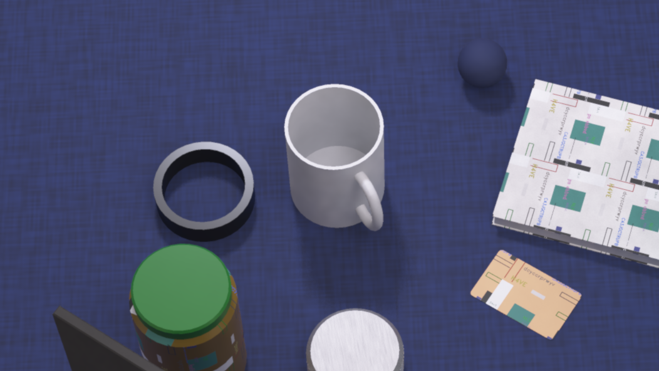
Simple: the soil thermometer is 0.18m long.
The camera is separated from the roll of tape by 1.94m.
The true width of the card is 0.05m.
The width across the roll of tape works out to 0.09m.
